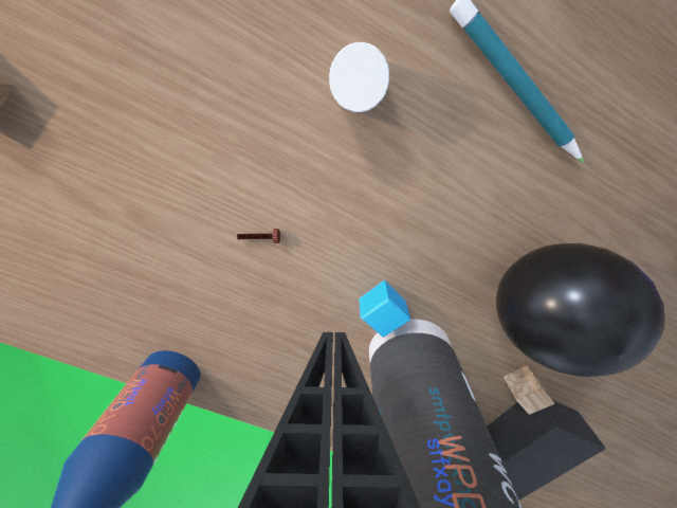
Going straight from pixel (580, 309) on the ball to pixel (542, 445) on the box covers 16.8 centimetres.
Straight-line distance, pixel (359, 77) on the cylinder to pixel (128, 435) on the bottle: 24.6 centimetres.
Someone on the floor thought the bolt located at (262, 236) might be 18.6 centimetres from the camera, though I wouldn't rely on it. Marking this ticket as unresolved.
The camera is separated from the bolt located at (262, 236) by 18.7 centimetres.
